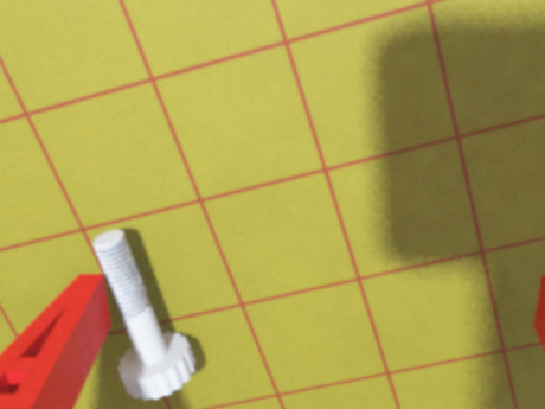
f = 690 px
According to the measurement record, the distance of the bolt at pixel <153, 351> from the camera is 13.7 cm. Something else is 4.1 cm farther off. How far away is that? 17.8 cm.
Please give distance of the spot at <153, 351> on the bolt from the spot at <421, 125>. 6.8 cm.
